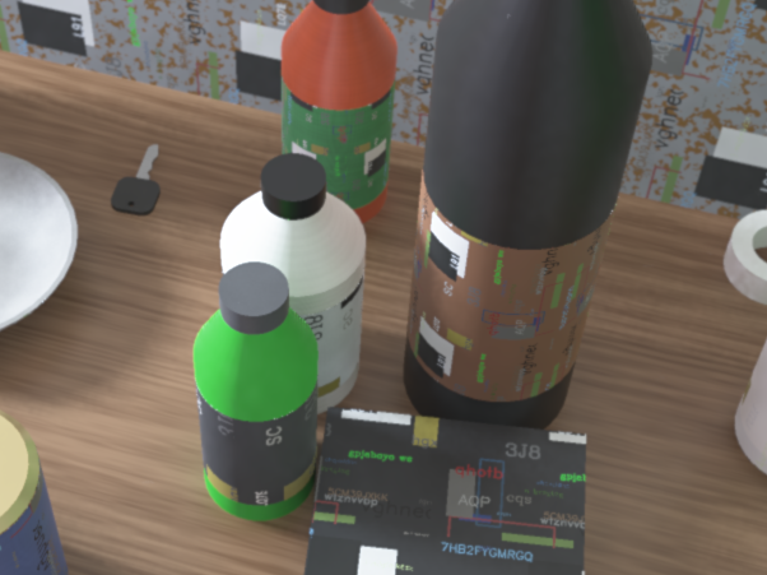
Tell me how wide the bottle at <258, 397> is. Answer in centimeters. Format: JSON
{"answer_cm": 5.4}
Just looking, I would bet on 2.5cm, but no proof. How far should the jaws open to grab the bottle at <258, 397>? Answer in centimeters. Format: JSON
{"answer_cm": 5.4}
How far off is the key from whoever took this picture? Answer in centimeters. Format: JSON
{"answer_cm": 85.7}
